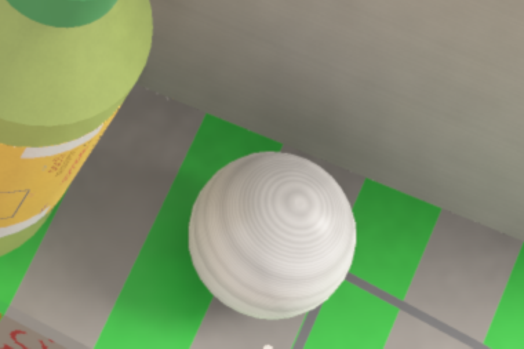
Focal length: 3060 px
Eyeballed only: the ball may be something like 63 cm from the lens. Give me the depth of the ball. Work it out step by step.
Actual size ≈ 3.9 cm
Edges: (189, 235), (355, 235)
Size in the image = 355 - 189 = 166 px
Distance = focal length × actual size / size in the image = 3060 × 3.9 / 166 = 71.9 cm
